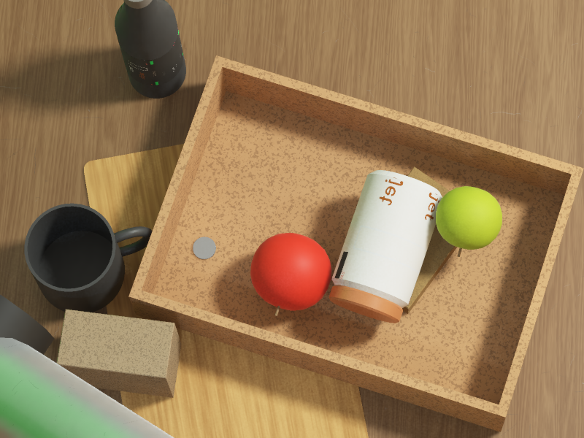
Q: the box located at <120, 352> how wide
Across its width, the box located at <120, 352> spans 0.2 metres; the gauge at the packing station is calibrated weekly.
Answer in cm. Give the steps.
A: Actual size ≈ 20.0 cm (your figure)
So the width is 20.0 cm.
